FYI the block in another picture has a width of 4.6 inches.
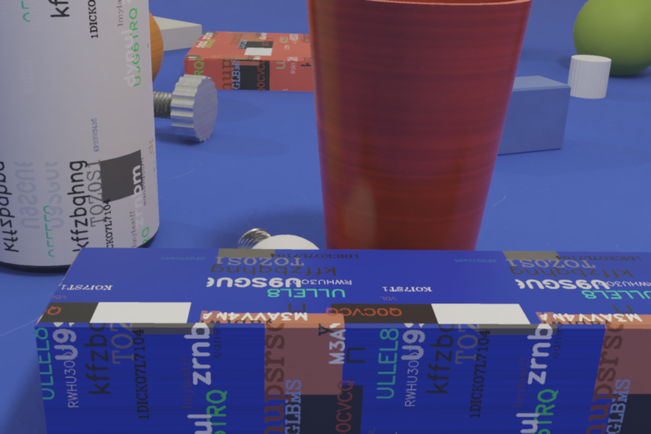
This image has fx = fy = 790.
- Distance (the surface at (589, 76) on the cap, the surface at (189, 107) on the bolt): 12.8 inches
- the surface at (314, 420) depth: 7.9 inches
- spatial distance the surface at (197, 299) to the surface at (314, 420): 1.7 inches
